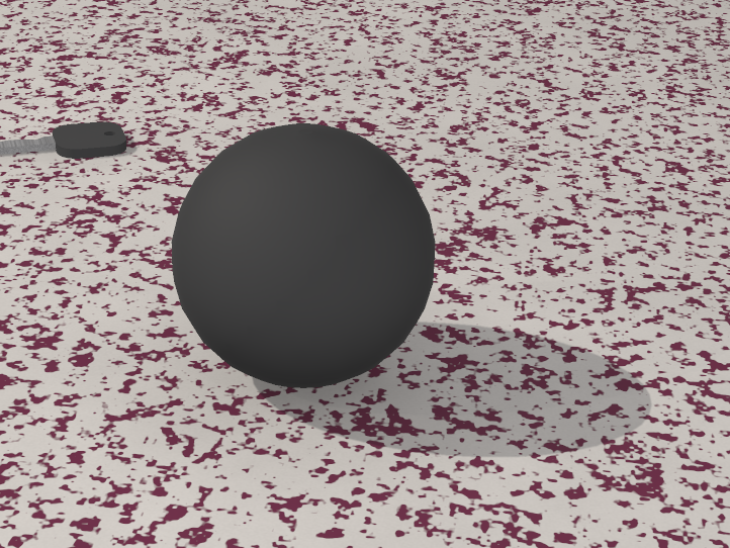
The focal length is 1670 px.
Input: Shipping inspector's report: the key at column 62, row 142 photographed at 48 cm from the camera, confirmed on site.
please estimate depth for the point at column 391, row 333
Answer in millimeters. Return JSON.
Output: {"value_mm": 344}
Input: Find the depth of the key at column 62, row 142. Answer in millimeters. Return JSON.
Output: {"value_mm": 480}
